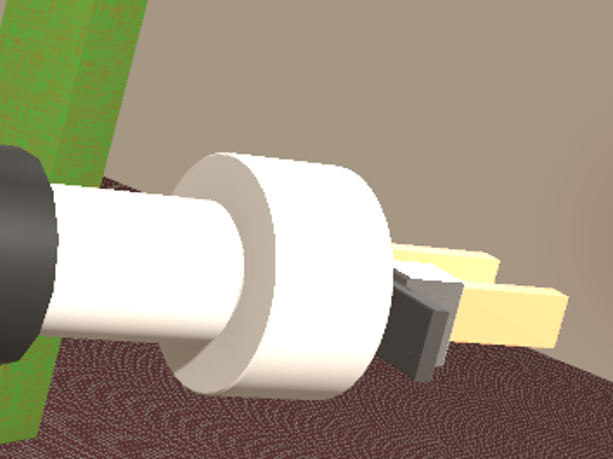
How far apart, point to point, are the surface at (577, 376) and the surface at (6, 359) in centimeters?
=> 490.9 cm
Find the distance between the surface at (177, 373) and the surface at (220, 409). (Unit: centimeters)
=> 356.7 cm
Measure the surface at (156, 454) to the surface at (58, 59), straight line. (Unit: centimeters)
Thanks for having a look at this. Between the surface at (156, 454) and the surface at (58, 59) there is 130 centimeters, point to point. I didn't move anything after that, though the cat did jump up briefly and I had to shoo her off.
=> 130 cm
